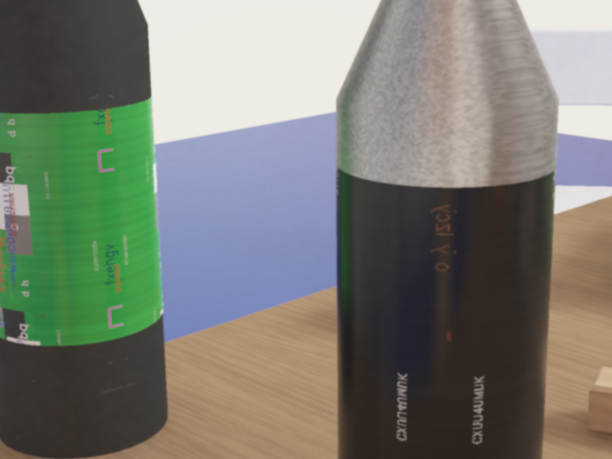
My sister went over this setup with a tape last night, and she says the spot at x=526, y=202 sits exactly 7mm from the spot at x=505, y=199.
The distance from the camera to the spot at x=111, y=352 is 353mm.
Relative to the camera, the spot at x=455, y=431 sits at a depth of 283mm.
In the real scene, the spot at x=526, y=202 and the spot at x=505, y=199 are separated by 7mm, point to point.
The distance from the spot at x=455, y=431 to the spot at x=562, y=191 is 2478mm.
